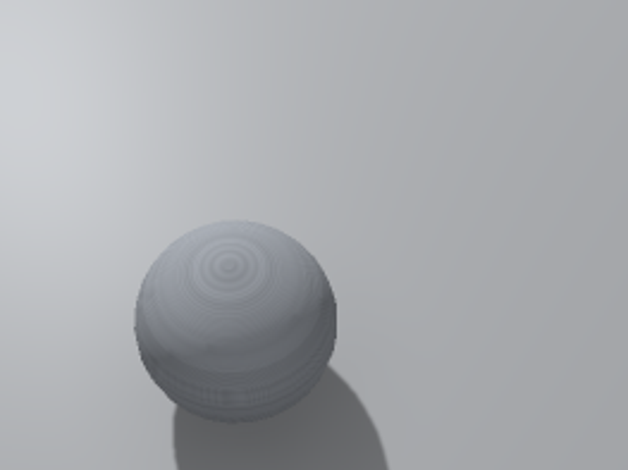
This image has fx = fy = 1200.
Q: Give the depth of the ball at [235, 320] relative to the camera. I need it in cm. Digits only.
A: 36
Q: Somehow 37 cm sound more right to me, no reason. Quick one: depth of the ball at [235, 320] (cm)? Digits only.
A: 36
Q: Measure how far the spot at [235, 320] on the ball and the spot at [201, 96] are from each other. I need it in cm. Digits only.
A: 16.1
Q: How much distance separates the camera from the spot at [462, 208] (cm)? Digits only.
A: 46.1
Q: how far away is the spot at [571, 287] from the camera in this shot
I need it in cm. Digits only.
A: 44
